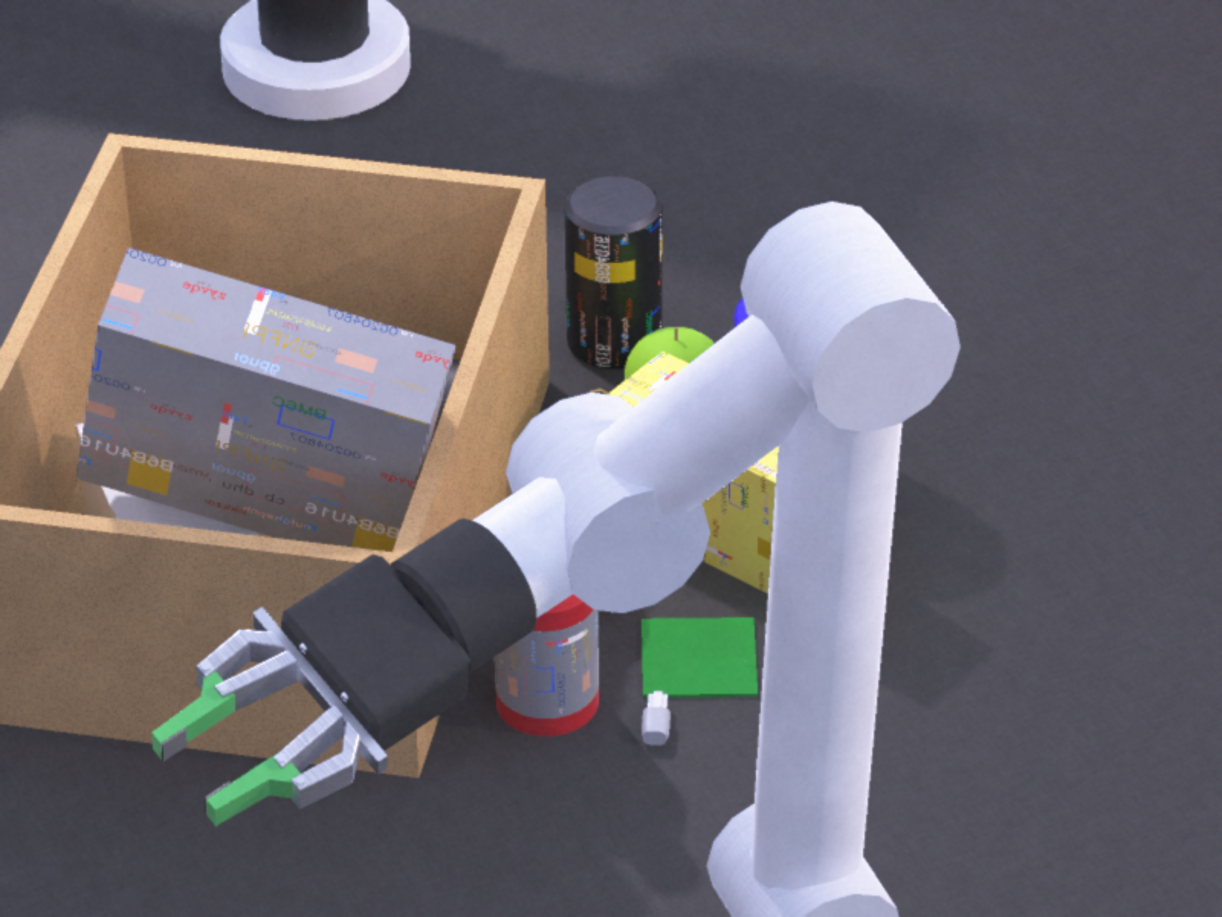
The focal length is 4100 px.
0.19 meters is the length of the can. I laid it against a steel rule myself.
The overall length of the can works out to 0.19 meters.
